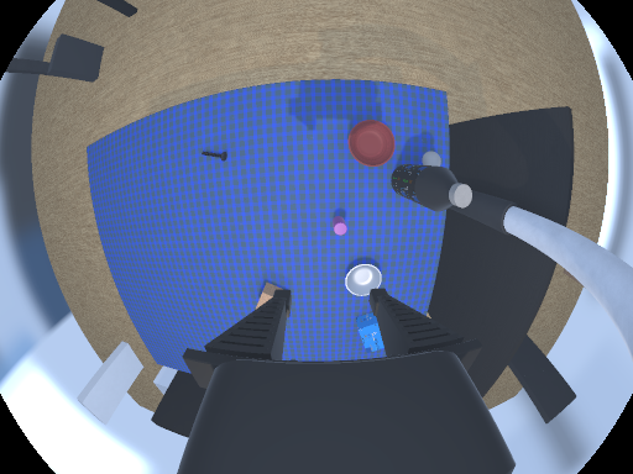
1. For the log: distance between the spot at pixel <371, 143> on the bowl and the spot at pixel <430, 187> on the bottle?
The distance is about 17.5 cm.
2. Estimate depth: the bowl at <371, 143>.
Estimated at 39.3 cm.
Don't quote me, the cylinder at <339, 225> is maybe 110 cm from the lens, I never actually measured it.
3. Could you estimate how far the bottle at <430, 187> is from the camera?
Somewhere near 26.9 cm.
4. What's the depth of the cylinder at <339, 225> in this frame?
That's 39.9 cm.
